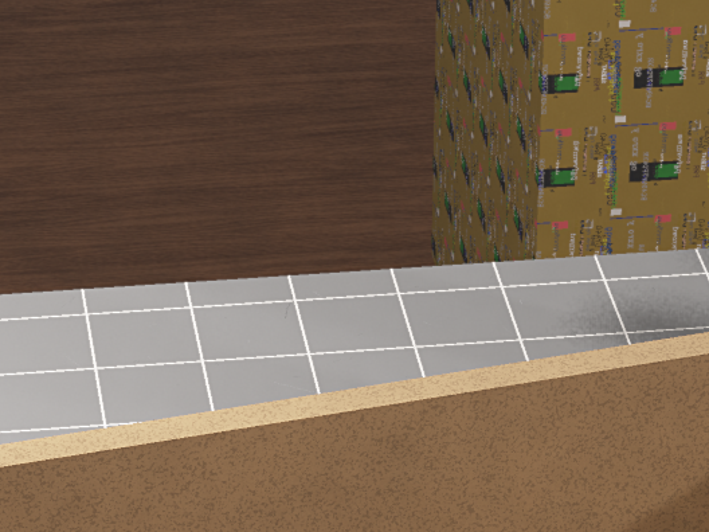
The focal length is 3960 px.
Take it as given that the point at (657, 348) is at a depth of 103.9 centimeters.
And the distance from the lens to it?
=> 103.9 centimeters
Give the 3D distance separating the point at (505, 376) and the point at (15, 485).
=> 13.2 centimeters
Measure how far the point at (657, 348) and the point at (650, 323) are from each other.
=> 29.6 centimeters
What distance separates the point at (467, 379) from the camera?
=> 102.5 centimeters
